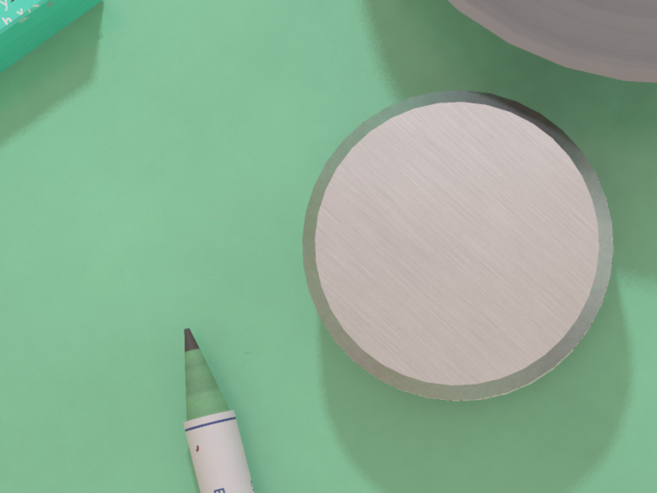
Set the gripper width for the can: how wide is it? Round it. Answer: Approx. 8 cm
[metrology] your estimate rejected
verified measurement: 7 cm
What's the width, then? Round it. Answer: 7 cm
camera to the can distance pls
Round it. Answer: Approx. 39 cm
